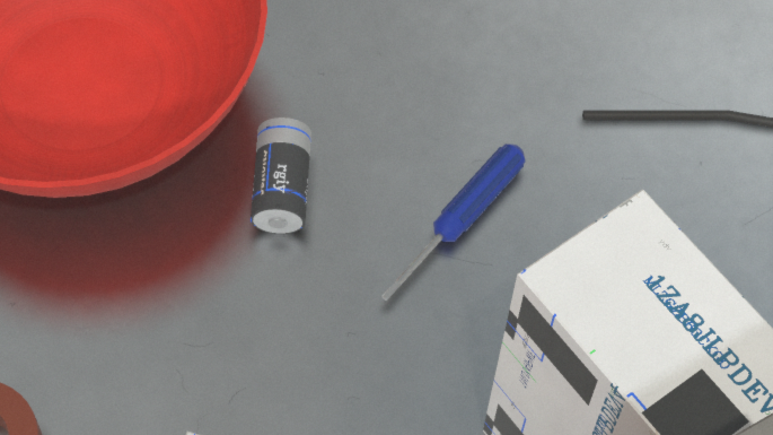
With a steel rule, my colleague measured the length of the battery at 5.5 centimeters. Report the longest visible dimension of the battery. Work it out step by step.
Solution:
True span = 5.5 cm (from the question)
There's nothing to calculate: the length is 5.5 cm.
